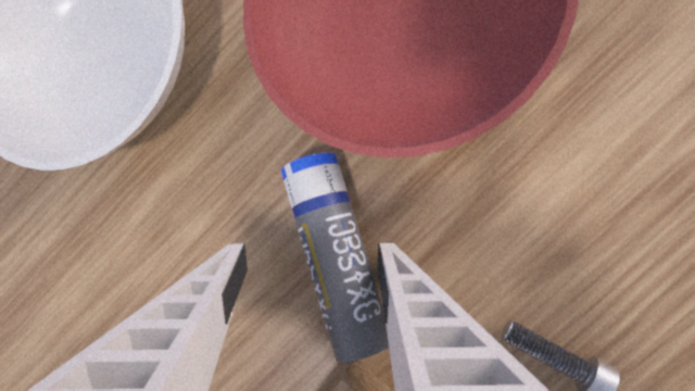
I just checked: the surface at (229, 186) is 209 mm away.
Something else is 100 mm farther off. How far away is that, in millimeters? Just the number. 309
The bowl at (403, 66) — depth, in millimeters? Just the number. 190
